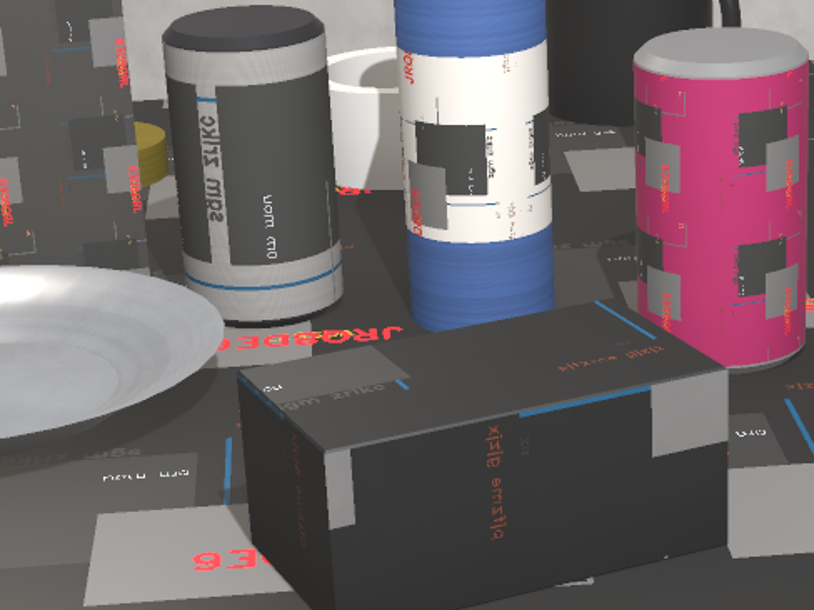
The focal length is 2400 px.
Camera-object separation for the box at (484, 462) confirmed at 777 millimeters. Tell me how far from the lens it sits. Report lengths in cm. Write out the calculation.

Distance ≈ 77.7 cm (from the question)
No estimate is needed, so the answer is 77.7 cm.
